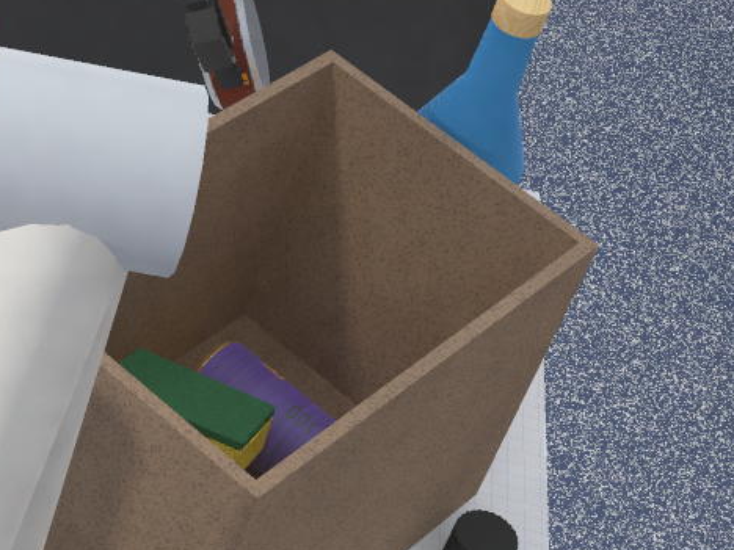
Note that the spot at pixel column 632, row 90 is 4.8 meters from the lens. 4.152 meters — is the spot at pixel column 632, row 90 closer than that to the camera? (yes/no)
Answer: no
